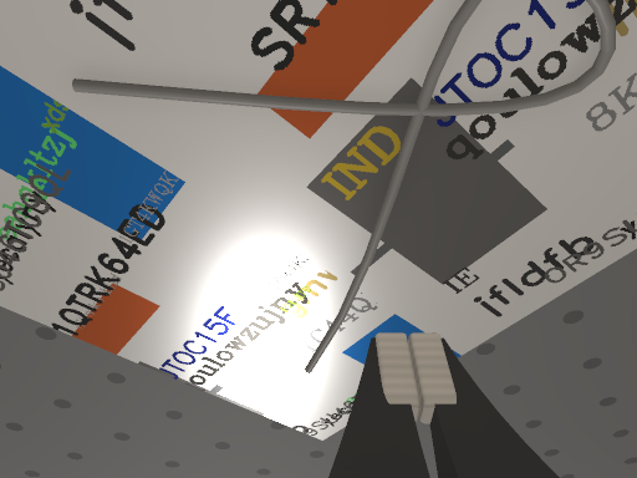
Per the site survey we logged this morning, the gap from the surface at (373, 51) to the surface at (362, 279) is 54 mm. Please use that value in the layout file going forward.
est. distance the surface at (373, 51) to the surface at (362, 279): 54 mm
